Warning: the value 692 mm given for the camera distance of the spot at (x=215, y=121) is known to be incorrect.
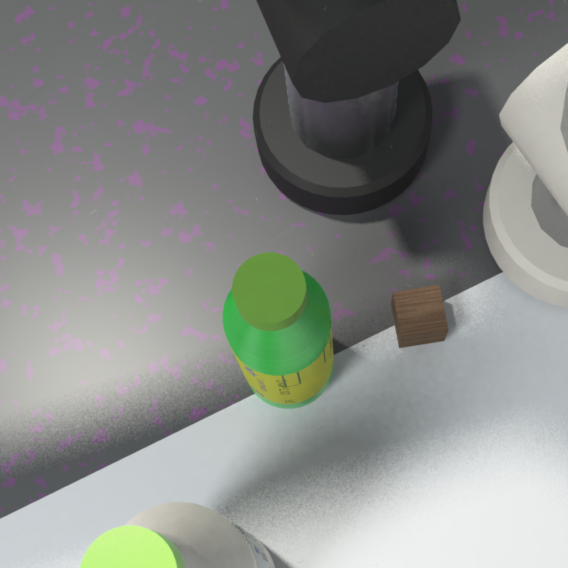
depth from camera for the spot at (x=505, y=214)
Roughly 549 mm.

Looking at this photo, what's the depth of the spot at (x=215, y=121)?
Roughly 613 mm.

